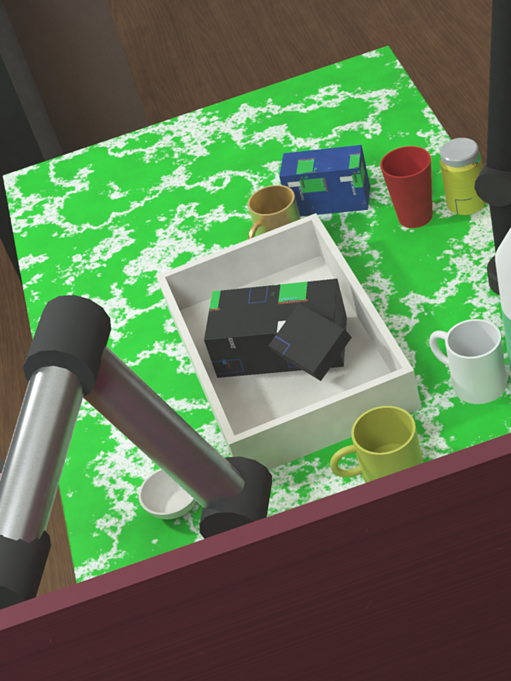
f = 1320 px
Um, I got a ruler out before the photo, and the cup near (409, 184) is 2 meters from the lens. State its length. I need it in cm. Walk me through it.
Depth ≈ 200.0 cm (your figure)
Edge pixels: (404, 146), (408, 227)
Apparent span = √((408 - 404)² + (227 - 146)²) = 81 px
Actual span = depth × apparent span / focal length = 200.0 × 81 / 1320 = 12.3 cm
